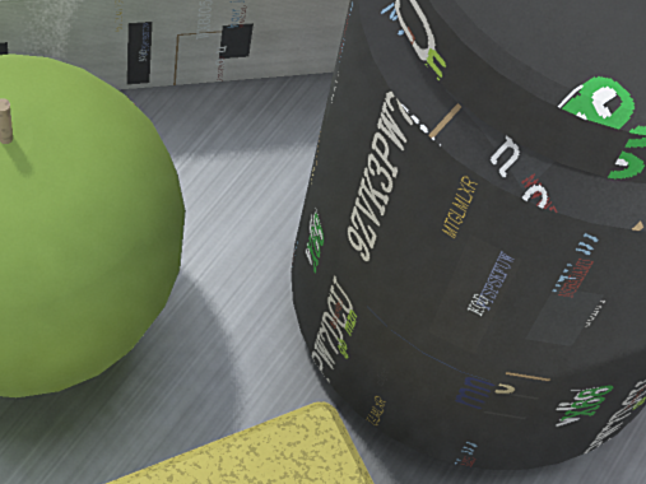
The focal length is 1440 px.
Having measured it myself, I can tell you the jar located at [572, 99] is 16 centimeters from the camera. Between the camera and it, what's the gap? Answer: 16 centimeters
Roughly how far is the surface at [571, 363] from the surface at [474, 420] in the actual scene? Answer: 2.5 centimeters
